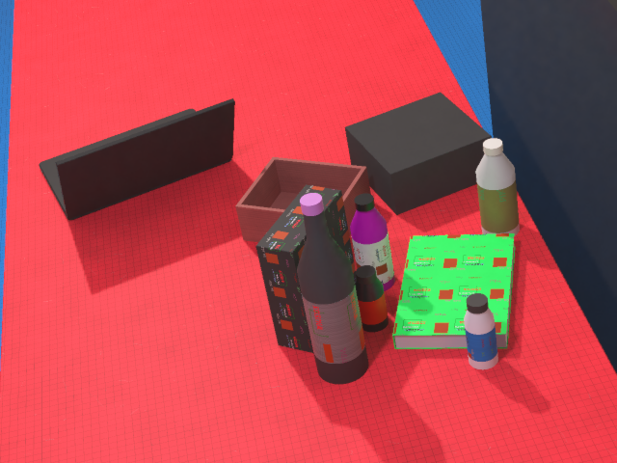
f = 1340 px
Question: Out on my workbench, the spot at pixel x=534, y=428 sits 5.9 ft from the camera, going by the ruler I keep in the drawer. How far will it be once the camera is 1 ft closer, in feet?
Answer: 4.9 ft.

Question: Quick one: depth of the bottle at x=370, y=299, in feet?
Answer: 6.5 ft.

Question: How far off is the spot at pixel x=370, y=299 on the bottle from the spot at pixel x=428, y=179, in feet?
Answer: 1.1 ft.

